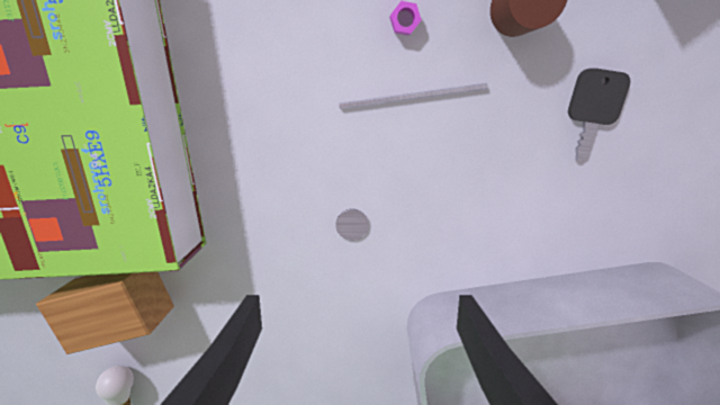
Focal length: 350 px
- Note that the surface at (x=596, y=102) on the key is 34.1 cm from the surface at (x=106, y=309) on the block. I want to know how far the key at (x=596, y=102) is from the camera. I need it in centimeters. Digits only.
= 22.3
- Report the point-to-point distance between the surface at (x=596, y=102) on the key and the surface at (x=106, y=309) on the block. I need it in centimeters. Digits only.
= 34.1
